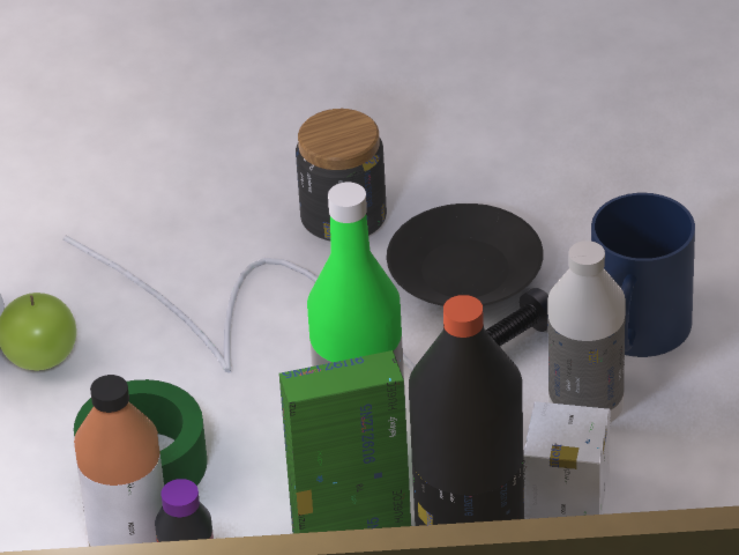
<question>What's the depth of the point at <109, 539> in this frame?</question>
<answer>8.6 feet</answer>
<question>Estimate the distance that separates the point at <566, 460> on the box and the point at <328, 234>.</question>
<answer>1.4 feet</answer>
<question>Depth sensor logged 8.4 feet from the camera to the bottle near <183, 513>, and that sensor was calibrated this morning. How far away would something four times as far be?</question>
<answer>33.6 feet</answer>
